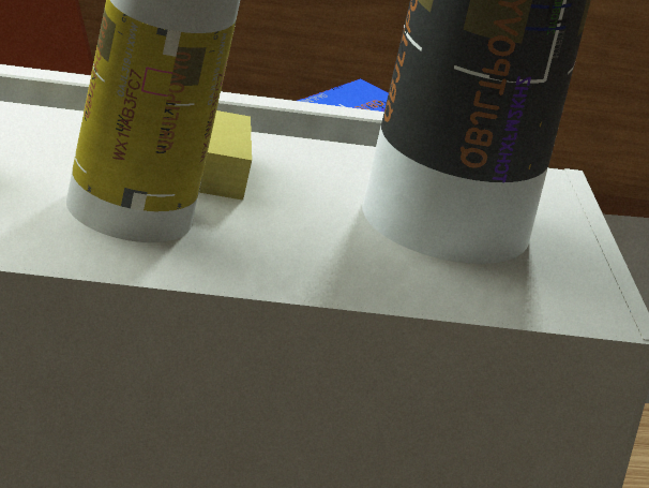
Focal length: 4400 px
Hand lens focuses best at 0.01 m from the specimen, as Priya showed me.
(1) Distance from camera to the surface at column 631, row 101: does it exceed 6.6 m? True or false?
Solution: False
